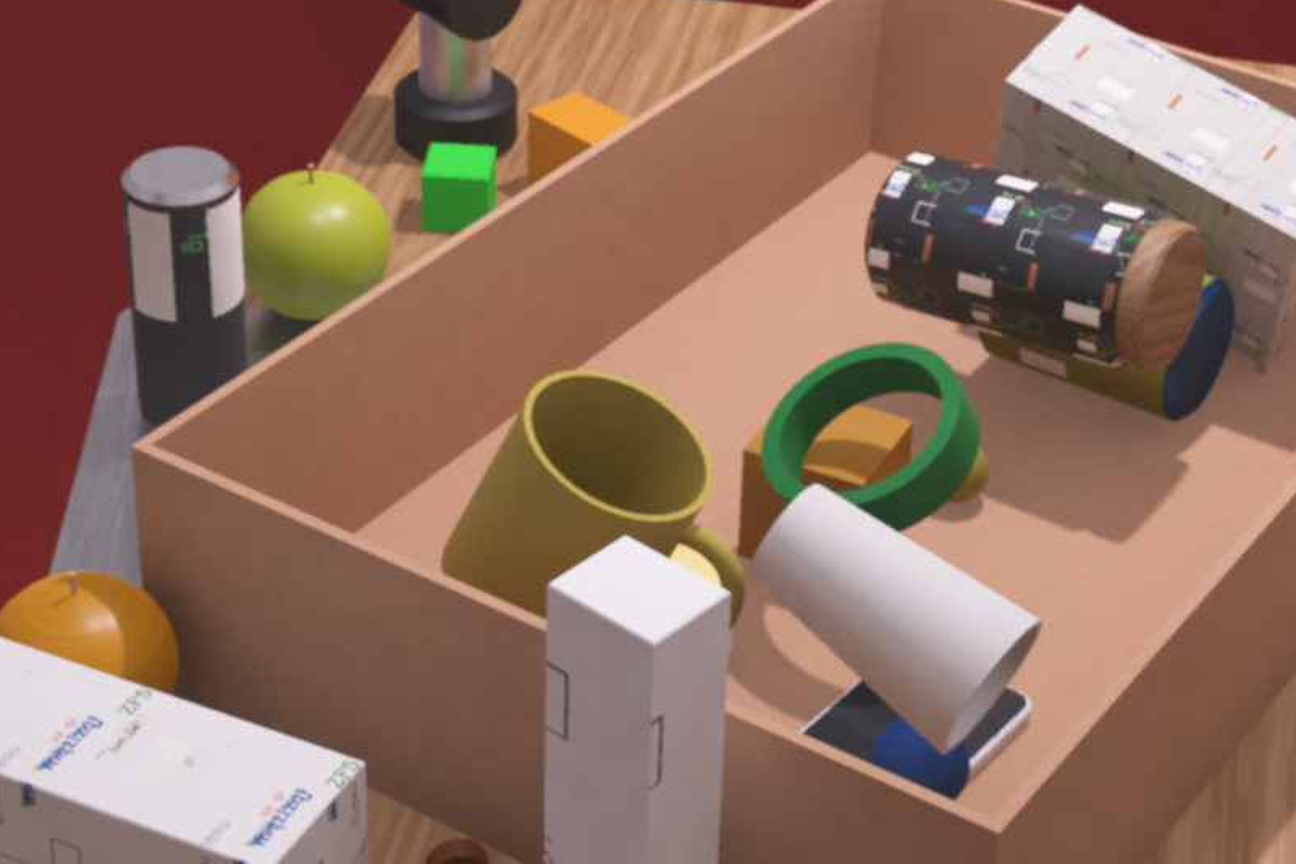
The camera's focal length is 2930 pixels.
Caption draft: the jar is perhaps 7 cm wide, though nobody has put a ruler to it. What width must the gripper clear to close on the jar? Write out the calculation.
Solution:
Distance from the camera ≈ 137.8 cm
Opposite edges: (1014, 339), (1053, 184)
Size in the image = √((1053 − 1014)² + (339 − 184)²) = 160 px
Physical size = distance from the camera × size in the image ÷ focal length = 137.8 × 160 ÷ 2930 = 7.5 cm
